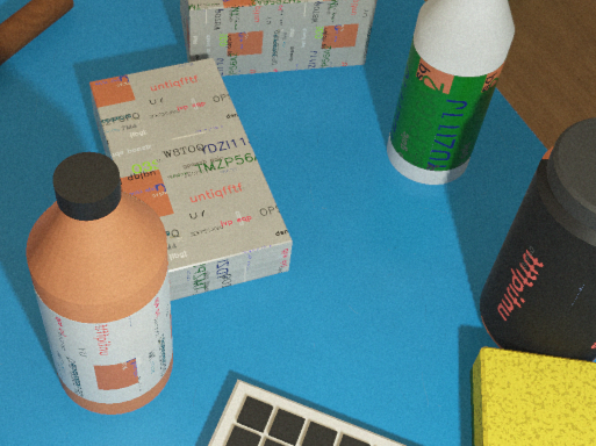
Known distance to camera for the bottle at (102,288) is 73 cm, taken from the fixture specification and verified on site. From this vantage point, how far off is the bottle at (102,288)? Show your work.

Distance from the camera = 73.0 cm (your figure)
Answer: 73.0 cm
